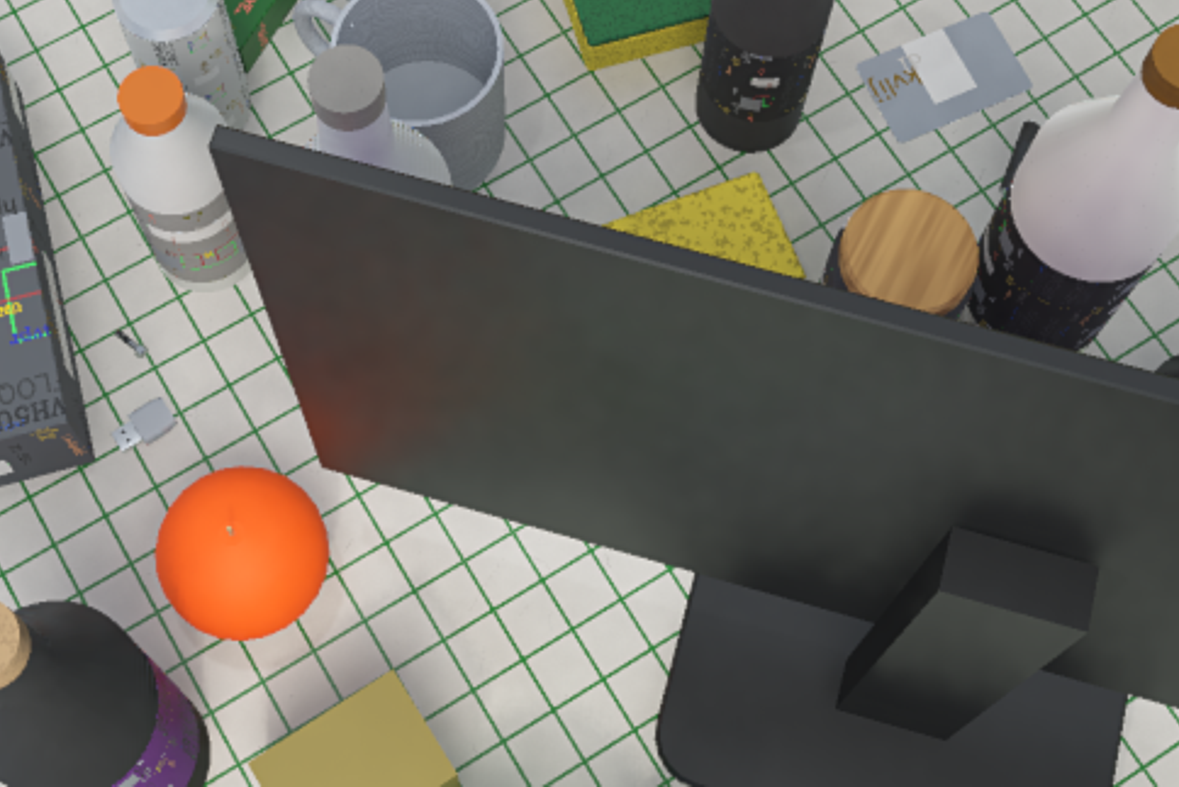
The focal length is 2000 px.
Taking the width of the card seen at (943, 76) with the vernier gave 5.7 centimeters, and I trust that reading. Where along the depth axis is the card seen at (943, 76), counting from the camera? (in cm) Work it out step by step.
Real size = 5.7 cm (as stated)
Edges: (926, 34), (961, 118)
Size in the image = sqrt((961 - 926)^2 + (118 - 34)^2) = 91 px
Depth = focal length * real size / size in the image = 2000 * 5.7 / 91 = 125.3 cm
